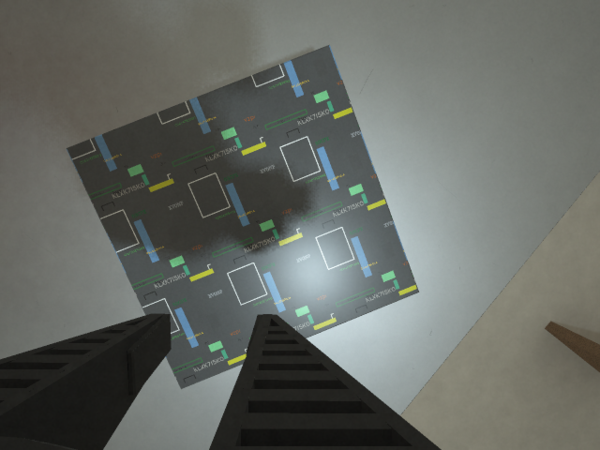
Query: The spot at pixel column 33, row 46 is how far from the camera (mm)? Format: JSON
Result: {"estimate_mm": 206}
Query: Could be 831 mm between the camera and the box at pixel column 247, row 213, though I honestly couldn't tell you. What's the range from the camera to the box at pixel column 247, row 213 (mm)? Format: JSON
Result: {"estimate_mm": 177}
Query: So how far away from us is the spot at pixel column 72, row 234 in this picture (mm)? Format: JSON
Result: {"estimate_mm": 220}
